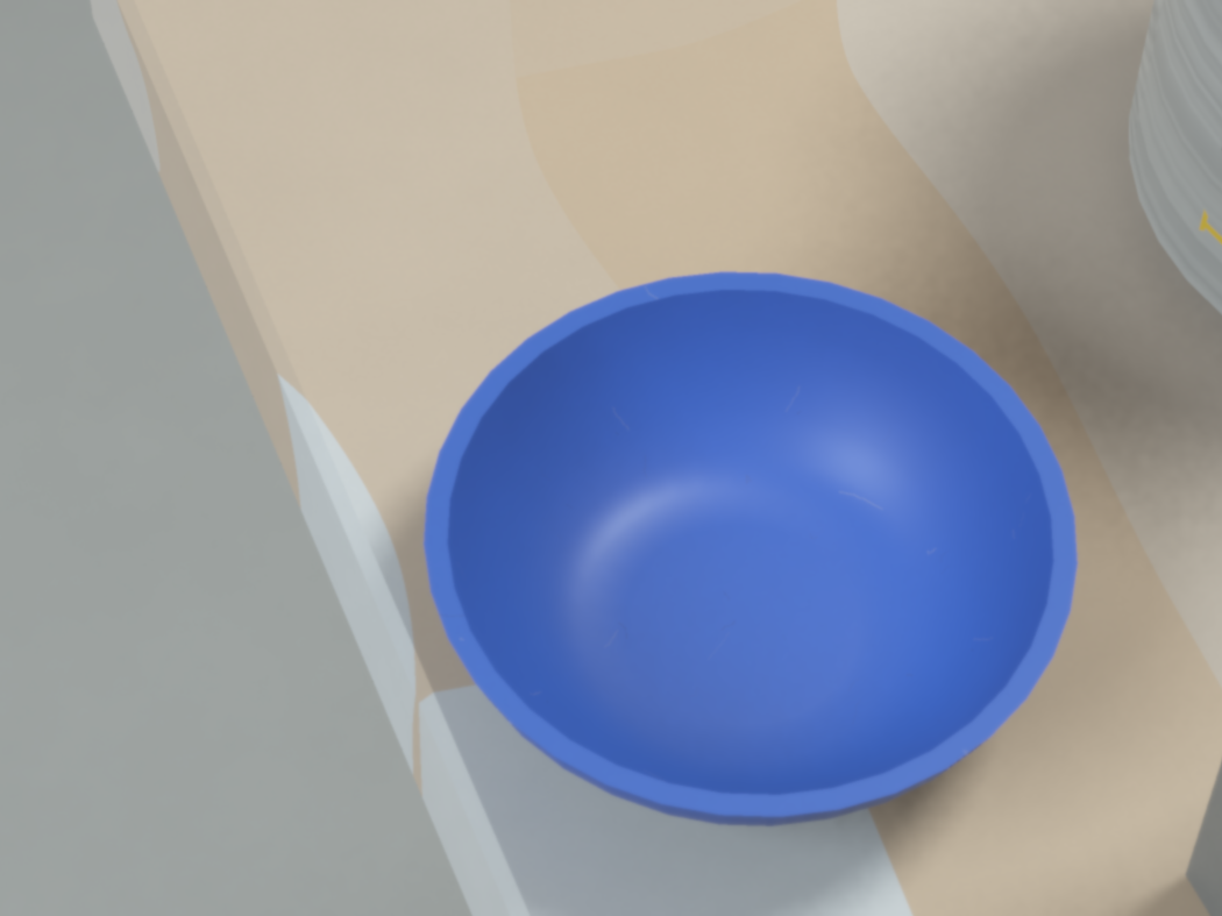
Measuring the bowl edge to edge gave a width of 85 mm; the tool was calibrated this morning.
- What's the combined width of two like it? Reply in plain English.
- That comes to 170 mm.
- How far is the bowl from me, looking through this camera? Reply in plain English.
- The range from the camera to the bowl is 497 mm.
